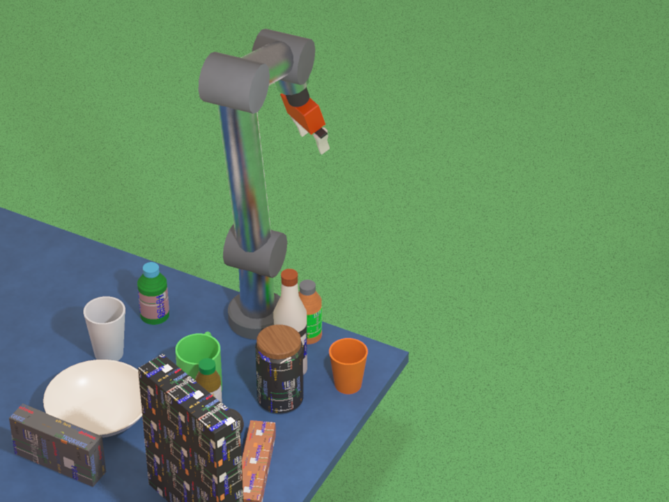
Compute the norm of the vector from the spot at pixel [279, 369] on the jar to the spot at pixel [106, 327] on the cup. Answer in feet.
1.1 feet
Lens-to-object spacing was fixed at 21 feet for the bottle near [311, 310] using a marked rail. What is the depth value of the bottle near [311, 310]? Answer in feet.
21 feet
